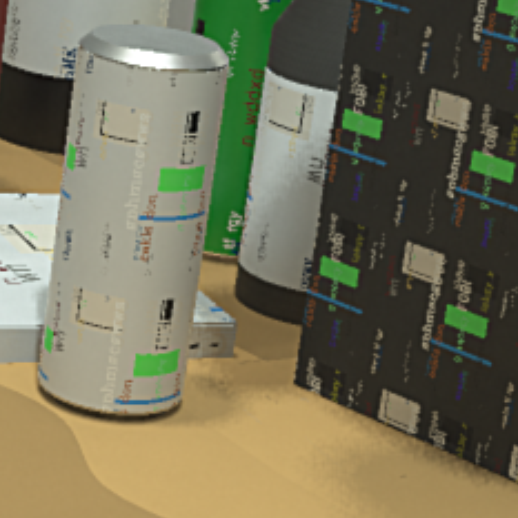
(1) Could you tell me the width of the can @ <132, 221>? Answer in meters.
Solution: 0.051 m
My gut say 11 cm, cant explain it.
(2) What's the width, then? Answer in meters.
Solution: 0.051 m
